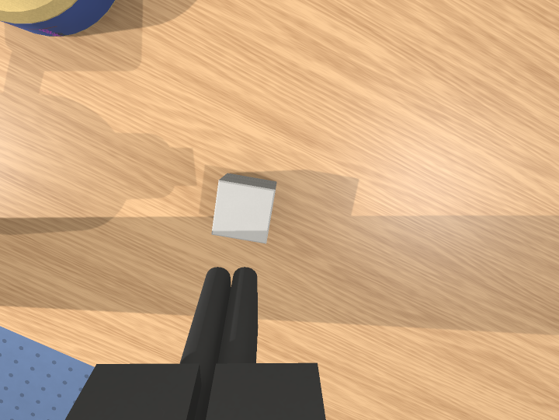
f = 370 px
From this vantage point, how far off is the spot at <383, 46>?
0.204m
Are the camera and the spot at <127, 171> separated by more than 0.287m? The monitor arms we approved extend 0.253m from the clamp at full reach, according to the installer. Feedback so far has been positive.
no
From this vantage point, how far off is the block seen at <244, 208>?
0.195m
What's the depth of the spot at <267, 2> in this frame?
0.2m
